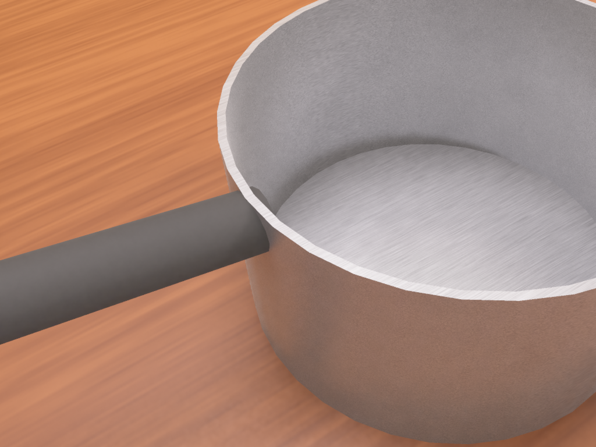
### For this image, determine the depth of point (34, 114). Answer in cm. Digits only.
39.5

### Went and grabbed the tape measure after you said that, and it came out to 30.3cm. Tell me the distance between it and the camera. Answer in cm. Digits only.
30.3

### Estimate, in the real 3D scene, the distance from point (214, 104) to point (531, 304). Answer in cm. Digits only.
19.7

